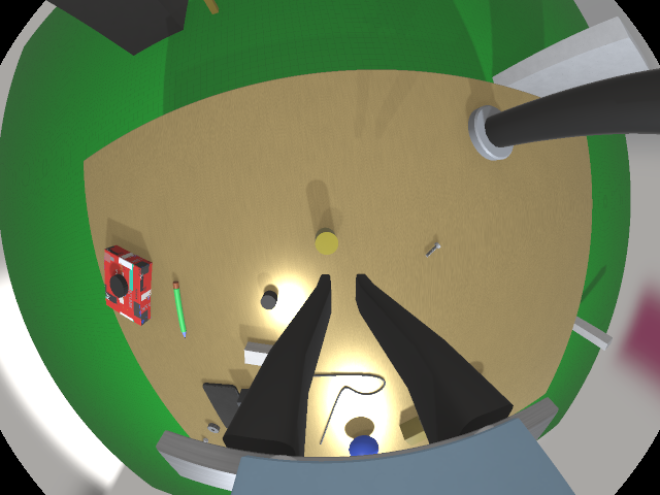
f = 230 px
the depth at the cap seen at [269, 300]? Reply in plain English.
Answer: 305mm, roughly.
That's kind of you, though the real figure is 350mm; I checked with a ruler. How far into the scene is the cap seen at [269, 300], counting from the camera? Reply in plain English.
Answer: Depth: 350mm.
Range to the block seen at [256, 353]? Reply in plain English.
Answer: That's 363mm.
